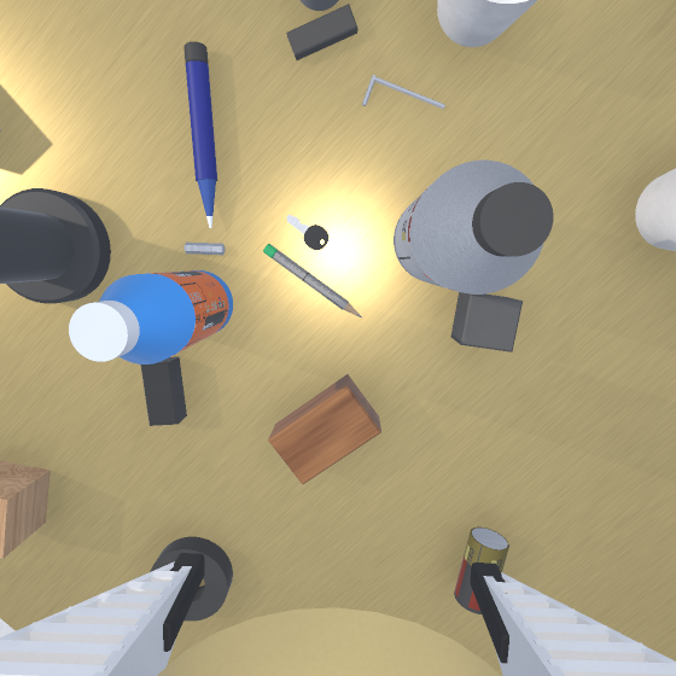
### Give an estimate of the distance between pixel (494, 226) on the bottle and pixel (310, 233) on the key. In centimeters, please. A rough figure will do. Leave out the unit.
20

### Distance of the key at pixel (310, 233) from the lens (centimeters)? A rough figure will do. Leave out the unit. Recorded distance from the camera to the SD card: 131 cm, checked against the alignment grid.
37

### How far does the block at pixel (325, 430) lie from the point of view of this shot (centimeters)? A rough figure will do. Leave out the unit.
36

